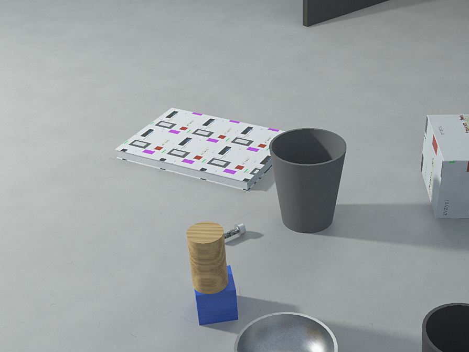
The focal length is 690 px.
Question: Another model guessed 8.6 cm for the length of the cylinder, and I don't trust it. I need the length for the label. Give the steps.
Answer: Depth ~ 69.0 cm
Opposite edges: (204, 221), (210, 294)
Size in the image = sqrt((210 - 204)**2 + (294 - 221)**2) = 73 px
True size = depth * size in the image / focal length = 69.0 * 73 / 690 = 7.3 cm
